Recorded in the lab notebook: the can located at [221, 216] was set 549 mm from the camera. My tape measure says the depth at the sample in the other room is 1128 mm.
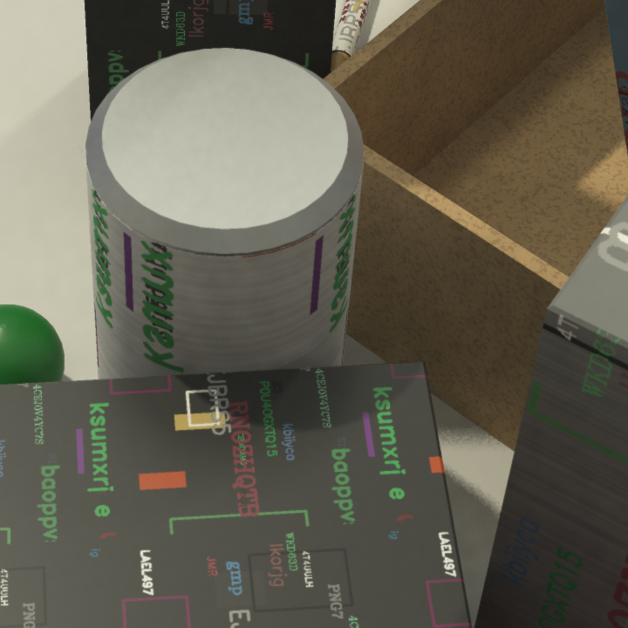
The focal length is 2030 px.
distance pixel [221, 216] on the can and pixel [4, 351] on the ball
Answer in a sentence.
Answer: It comes to 133 mm.
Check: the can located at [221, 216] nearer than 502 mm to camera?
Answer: No
